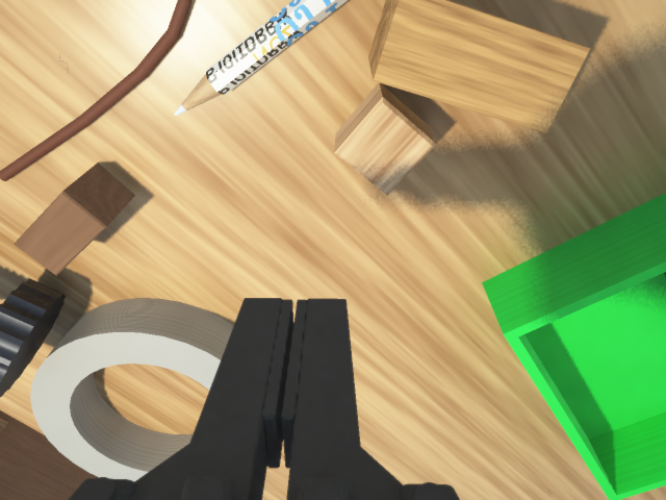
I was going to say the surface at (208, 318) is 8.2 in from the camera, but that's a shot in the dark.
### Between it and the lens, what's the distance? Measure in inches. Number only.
8.9

